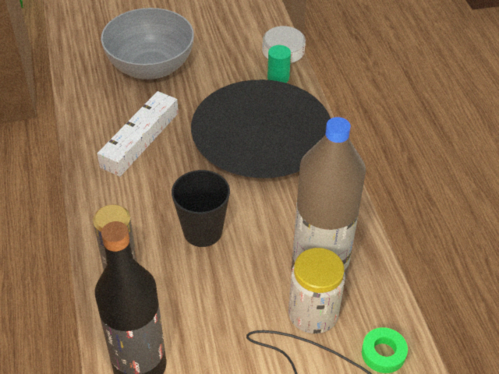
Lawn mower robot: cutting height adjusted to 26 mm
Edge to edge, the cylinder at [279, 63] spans 40 mm.
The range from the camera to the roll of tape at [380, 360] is 1097 mm.
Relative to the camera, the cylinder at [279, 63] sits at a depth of 1475 mm.
